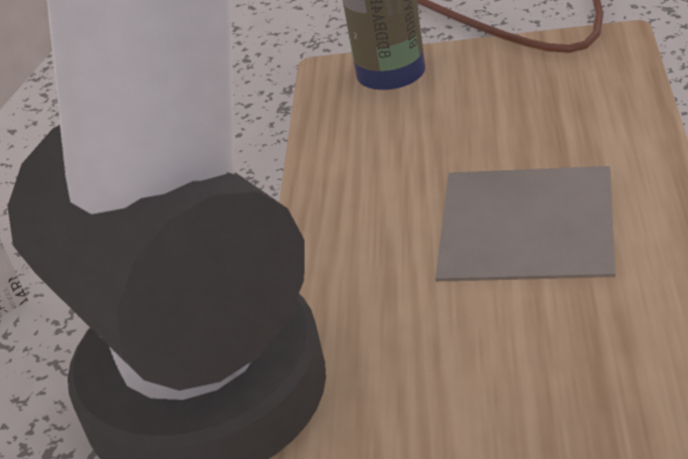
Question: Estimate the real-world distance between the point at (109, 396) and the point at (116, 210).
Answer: 0.111 metres

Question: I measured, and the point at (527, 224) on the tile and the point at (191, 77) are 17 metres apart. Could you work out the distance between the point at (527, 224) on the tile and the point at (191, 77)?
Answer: 17 metres can't be right. It looks like about 0.255 metres.

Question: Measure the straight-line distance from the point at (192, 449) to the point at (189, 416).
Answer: 0.015 metres

